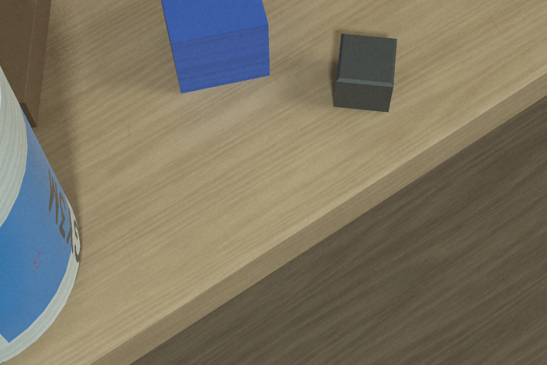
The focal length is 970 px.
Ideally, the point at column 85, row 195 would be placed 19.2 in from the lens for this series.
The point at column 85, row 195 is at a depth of 14.2 in.
